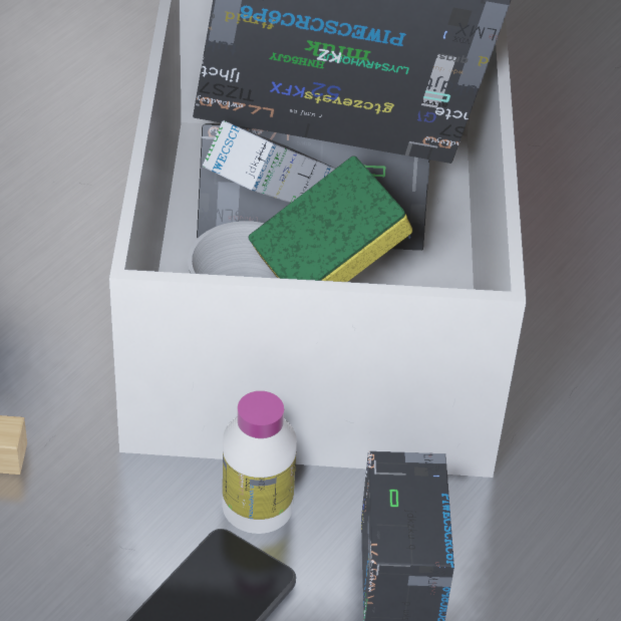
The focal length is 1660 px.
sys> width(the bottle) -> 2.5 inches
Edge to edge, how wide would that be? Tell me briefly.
2.5 inches wide.
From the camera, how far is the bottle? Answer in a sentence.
That's 57.1 inches.
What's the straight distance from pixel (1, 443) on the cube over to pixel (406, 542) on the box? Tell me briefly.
Straight line: 15.5 inches.
